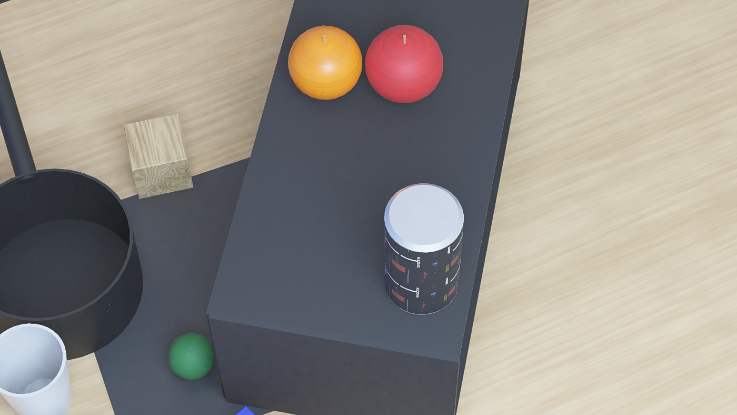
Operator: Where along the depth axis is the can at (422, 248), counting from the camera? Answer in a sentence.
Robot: The can at (422, 248) is at a depth of 130 cm.
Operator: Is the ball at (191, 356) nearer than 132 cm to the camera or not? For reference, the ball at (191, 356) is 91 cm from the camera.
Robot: yes
